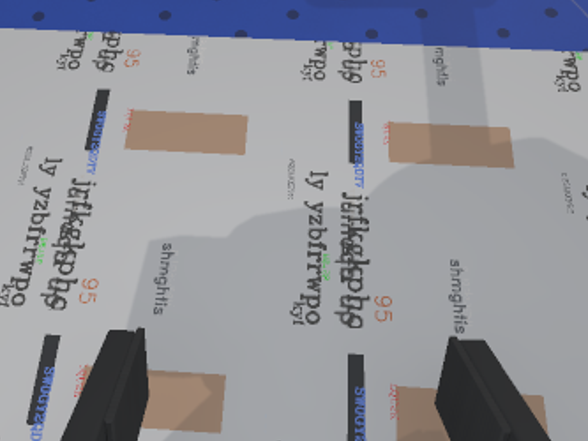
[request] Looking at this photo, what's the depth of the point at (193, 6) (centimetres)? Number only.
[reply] 16.7
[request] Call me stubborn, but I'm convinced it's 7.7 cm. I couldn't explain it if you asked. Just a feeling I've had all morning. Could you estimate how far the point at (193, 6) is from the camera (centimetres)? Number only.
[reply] 16.7
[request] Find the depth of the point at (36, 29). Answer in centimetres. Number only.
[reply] 16
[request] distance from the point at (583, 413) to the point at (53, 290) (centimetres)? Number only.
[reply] 12.4
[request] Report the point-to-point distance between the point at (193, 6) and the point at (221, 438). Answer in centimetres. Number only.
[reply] 12.5
